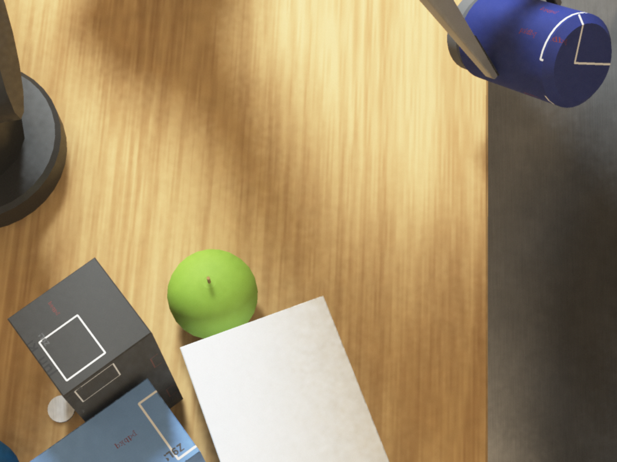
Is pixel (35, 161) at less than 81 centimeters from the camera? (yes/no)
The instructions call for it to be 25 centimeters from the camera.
No.
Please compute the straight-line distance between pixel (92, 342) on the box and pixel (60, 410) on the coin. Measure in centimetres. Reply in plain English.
About 21 centimeters apart.
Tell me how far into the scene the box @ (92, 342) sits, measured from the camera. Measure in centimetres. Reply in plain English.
81 centimeters, roughly.
